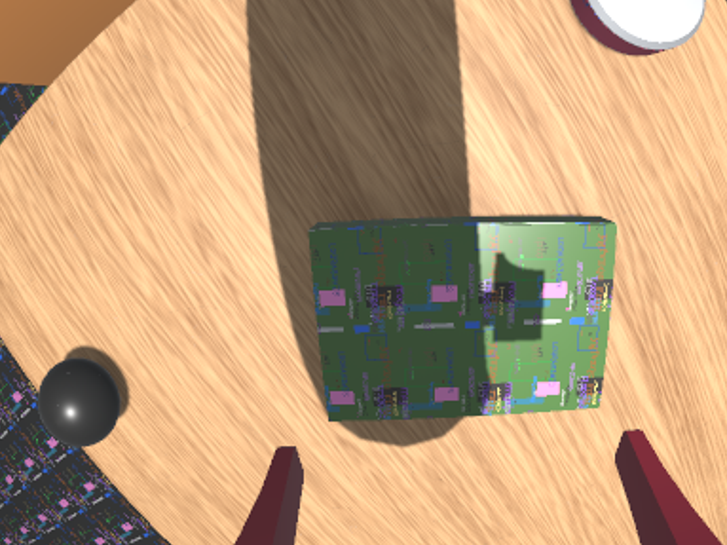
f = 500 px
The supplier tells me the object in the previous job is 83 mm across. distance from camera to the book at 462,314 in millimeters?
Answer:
I'd estimate 293 mm.
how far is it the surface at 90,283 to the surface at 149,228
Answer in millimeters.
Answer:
Around 70 mm, point to point.
